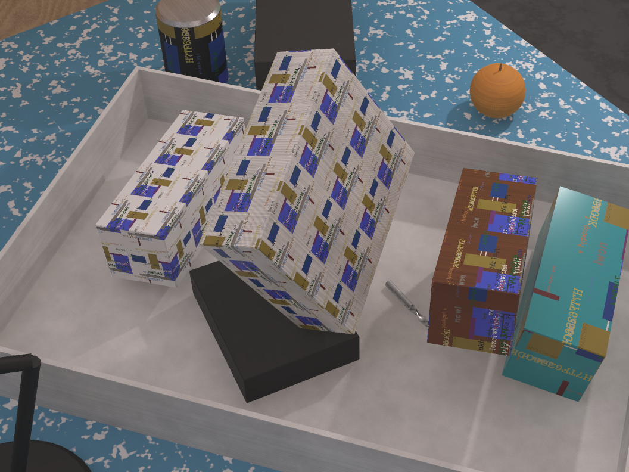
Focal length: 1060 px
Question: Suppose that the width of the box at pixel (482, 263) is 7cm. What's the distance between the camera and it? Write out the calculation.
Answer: Physical span = 7.0 cm, as given
Endpoints: (439, 253), (524, 267)
Span in pixels = sqrt((524 - 439)**2 + (267 - 253)**2) = 86 px
Depth = focal length * physical span / span in pixels = 1060 * 7.0 / 86 = 86.3 cm
